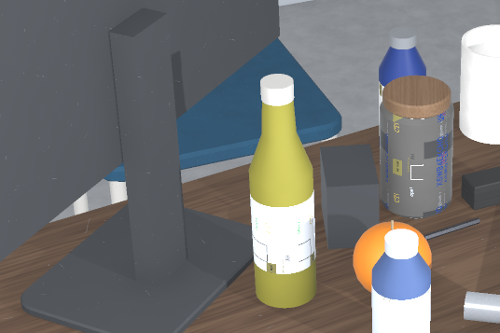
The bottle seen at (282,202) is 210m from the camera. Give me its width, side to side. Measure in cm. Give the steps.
210m can't be right, so I'll go by the picture.
Depth ≈ 146.0 cm
Endpoints: (250, 191), (313, 189)
Size in pixels = √((313 − 250)² + (191 − 189)²) = 63 px
Focal length ≈ 1570 px
Actual size = depth × size in pixels / focal length = 146.0 × 63 / 1570 = 5.9 cm
